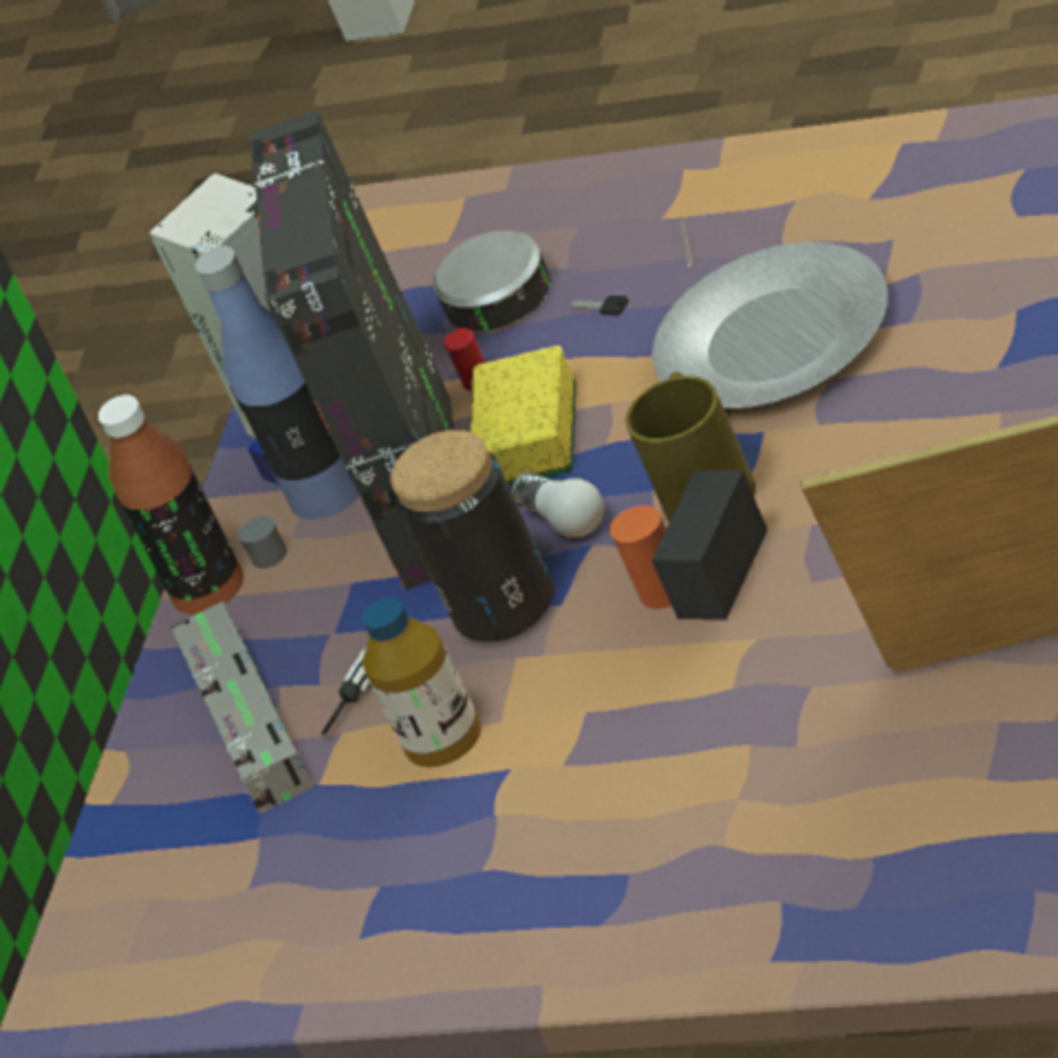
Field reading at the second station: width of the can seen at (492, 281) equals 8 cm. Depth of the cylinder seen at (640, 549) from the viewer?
About 411 cm
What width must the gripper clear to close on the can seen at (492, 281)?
8 cm
